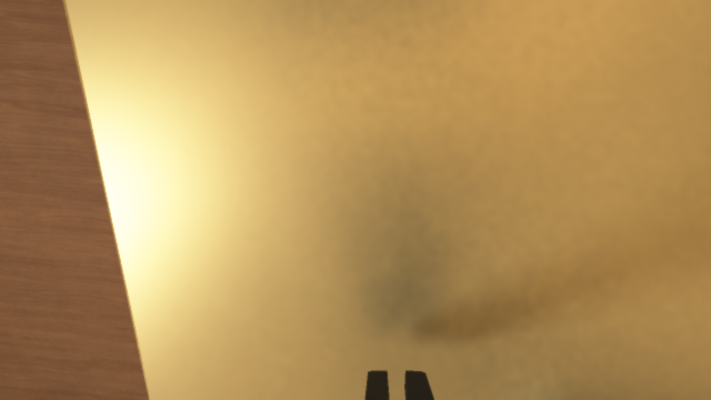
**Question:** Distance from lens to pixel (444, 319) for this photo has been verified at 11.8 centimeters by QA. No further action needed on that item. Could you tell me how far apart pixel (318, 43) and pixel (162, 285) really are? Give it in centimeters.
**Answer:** 8.1 centimeters

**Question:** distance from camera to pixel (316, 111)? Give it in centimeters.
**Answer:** 9.2 centimeters

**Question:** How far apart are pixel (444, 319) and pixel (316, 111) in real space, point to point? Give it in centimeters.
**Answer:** 7 centimeters

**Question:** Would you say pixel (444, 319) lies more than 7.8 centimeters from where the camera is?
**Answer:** yes

